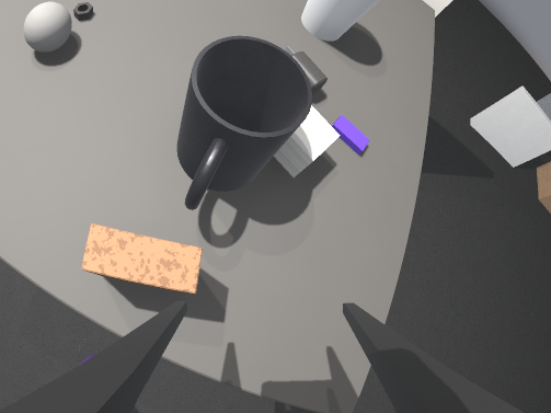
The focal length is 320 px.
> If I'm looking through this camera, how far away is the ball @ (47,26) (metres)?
0.204 m
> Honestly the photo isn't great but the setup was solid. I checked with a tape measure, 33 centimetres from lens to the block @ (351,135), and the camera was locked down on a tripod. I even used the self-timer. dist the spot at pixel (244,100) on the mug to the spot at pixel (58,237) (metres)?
0.194 m
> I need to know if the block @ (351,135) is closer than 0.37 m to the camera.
Yes
